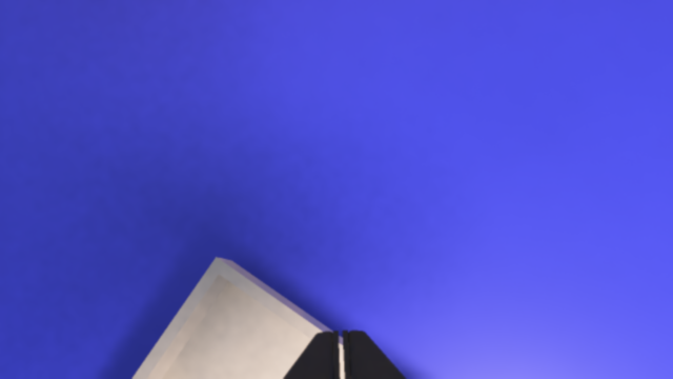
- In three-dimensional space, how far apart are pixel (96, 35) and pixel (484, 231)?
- 21.7 cm
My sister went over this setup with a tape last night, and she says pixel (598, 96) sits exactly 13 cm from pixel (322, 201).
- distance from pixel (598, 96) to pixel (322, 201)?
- 13 cm
